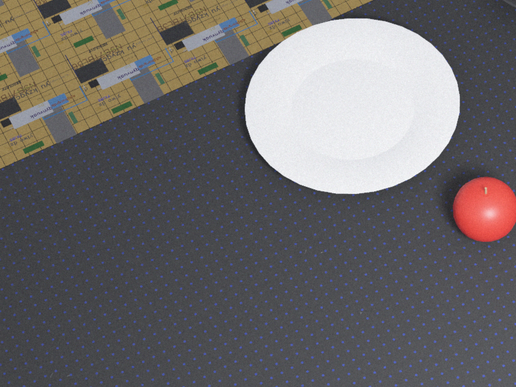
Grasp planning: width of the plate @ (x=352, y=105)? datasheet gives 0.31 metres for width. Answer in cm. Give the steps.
Actual span ≈ 31.0 cm, as given
No estimate is needed, so the answer is 31.0 cm.
